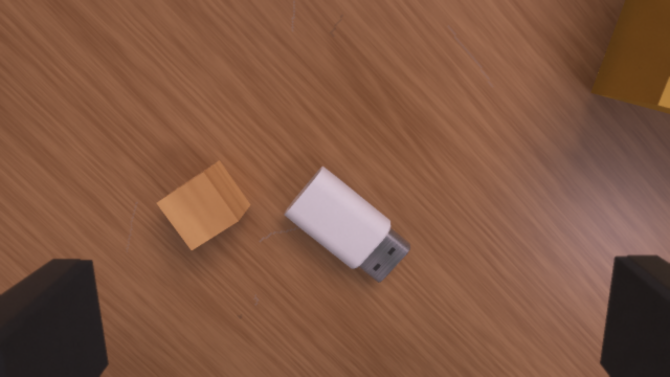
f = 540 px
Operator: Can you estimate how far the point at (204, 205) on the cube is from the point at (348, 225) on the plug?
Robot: 1.6 inches.
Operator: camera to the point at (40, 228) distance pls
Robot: 6.9 inches.
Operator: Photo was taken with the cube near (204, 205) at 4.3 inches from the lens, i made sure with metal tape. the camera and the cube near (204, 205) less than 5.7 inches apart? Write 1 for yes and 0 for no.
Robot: 1
